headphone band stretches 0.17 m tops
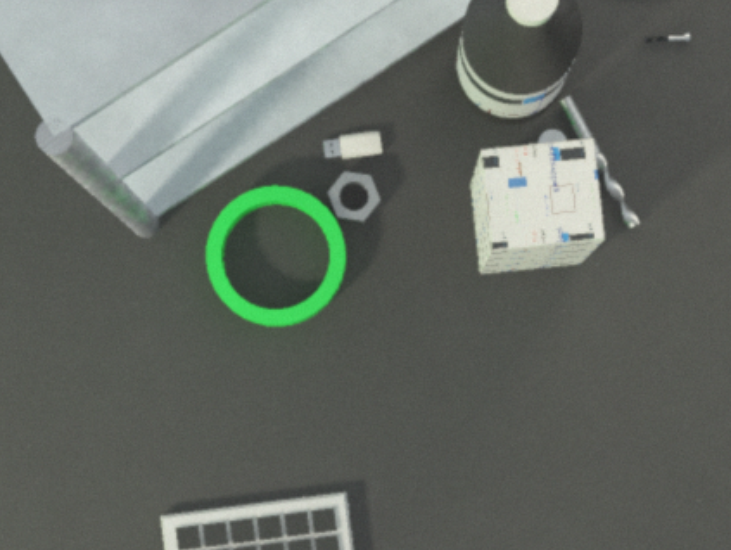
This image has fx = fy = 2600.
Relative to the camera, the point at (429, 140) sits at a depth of 1.83 m.
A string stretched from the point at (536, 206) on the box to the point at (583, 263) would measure 0.22 m.
